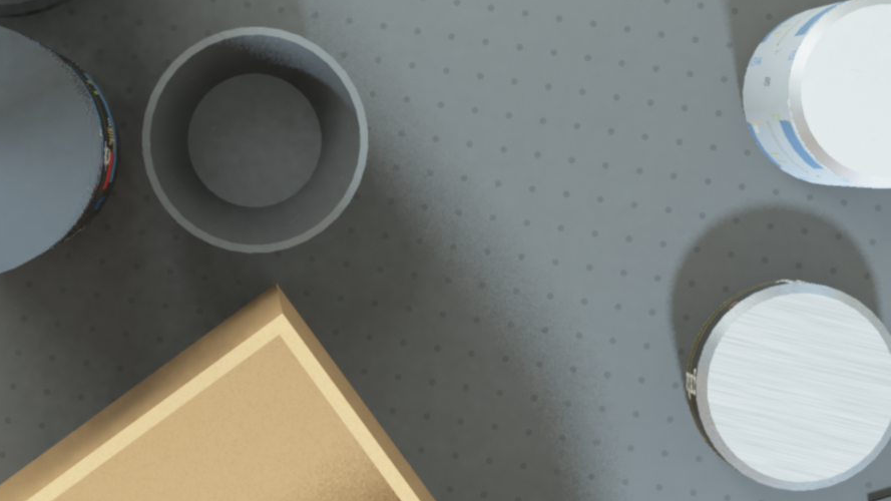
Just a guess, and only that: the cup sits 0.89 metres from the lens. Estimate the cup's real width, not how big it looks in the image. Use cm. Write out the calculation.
Depth ≈ 112.9 cm
Opposite edges: (142, 139), (367, 139)
Apparent size = 367 - 142 = 225 px
Focal length ≈ 2890 px
True size = depth × apparent size / focal length = 112.9 × 225 / 2890 = 8.8 cm
